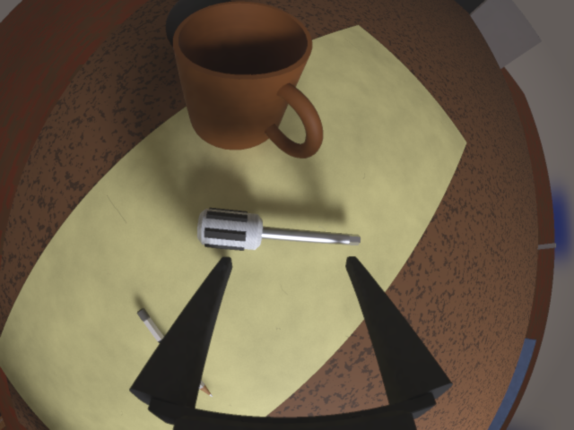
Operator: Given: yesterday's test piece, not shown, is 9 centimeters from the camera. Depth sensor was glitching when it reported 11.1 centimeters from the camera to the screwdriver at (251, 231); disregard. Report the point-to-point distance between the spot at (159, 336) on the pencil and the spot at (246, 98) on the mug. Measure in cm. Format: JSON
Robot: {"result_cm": 16.1}
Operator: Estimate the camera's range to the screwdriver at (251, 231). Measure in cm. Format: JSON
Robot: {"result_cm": 13.6}
